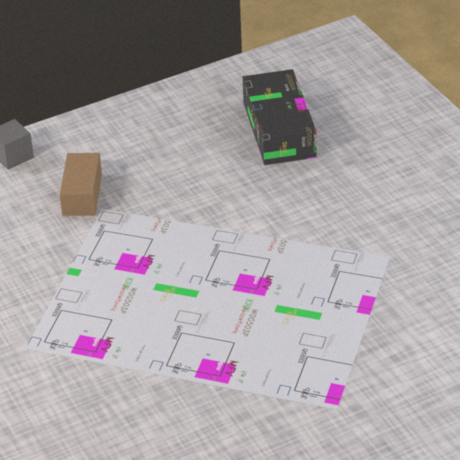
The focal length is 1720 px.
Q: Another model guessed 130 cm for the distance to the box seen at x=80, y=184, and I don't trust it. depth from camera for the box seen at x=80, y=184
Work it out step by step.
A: Physical span ≈ 3.9 cm
Opposite edges: (62, 181), (99, 187)
Span in pixels = √((99 − 62)² + (187 − 181)²) = 37 px
Depth = focal length × physical span / span in pixels = 1720 × 3.9 / 37 = 181.3 cm
